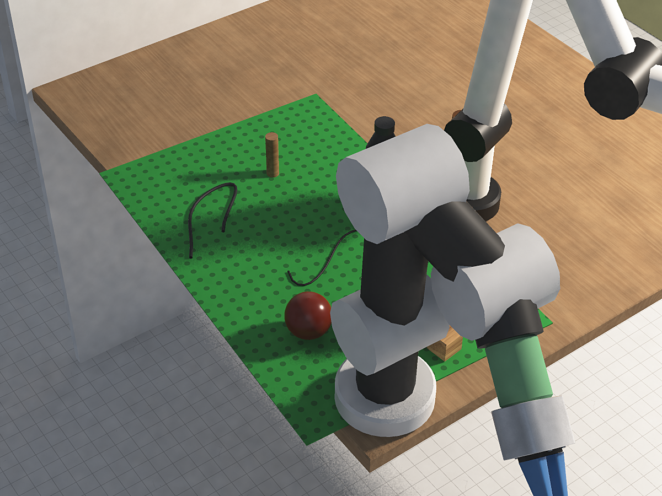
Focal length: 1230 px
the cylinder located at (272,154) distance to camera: 6.3 ft.
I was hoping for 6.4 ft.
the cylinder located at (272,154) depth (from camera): 6.3 ft.
